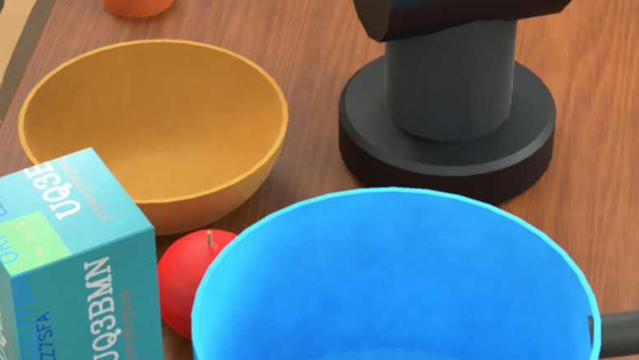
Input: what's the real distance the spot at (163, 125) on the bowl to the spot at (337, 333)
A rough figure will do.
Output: approximately 23 cm
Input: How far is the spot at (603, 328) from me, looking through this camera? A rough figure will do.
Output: approximately 97 cm
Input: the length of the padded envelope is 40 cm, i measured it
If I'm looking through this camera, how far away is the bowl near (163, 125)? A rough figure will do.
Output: approximately 126 cm
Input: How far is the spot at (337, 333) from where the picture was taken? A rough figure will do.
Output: approximately 110 cm
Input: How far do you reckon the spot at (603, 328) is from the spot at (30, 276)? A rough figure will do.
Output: approximately 29 cm
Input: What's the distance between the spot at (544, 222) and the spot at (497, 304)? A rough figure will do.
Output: approximately 15 cm
